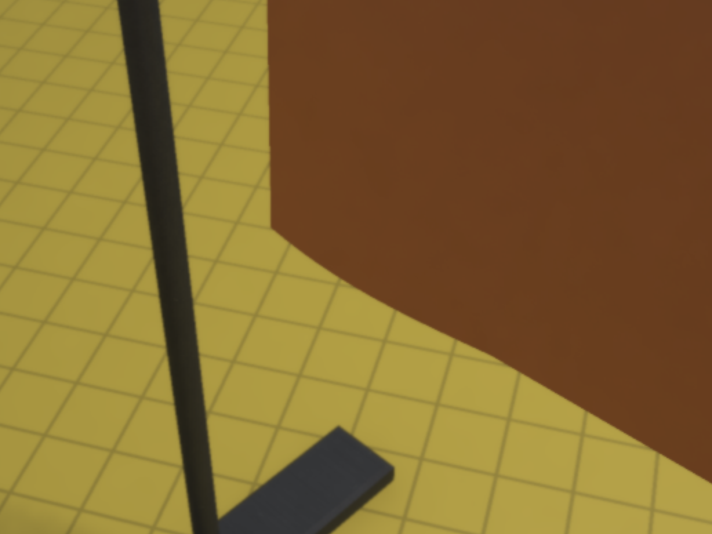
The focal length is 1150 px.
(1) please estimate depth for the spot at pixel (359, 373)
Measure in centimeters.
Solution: 49 cm
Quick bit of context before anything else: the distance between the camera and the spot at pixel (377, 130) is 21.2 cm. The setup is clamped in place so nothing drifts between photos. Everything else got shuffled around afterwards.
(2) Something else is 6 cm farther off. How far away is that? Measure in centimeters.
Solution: 27.2 cm
